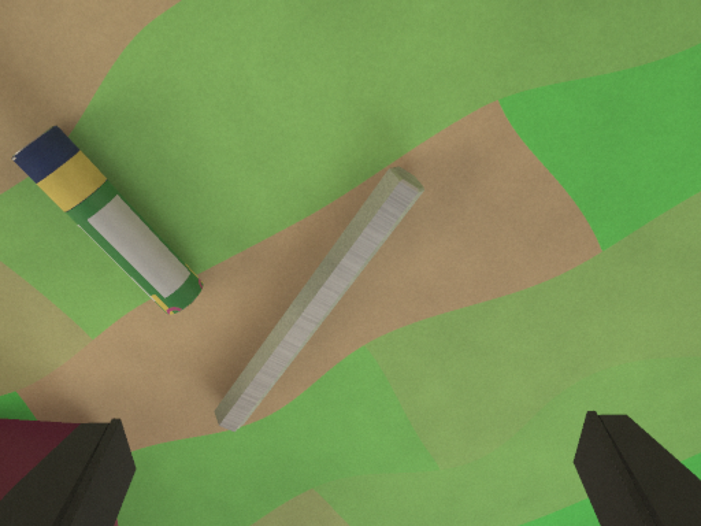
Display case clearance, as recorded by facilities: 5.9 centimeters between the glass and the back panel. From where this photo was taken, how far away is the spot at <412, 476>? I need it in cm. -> 16.8
